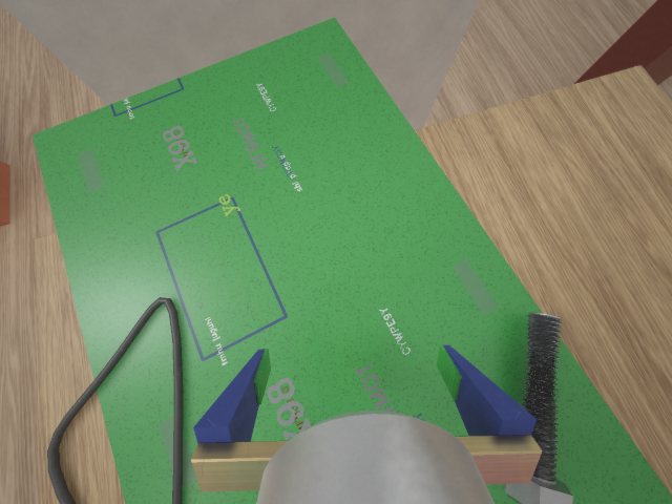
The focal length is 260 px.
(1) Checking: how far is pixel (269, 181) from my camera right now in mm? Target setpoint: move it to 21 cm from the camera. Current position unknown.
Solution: 235
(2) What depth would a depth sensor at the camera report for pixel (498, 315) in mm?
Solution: 203
